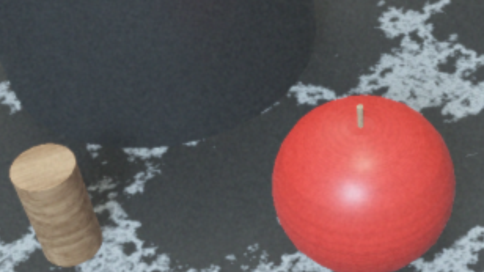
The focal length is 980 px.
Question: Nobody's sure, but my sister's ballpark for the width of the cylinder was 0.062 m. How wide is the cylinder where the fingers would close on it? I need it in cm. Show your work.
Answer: Depth ≈ 40.9 cm
Endpoints: (29, 217), (87, 192)
Apparent span = sqrt((87 - 29)^2 + (217 - 192)^2) = 63 px
Physical span = depth * apparent span / focal length = 40.9 * 63 / 980 = 2.6 cm
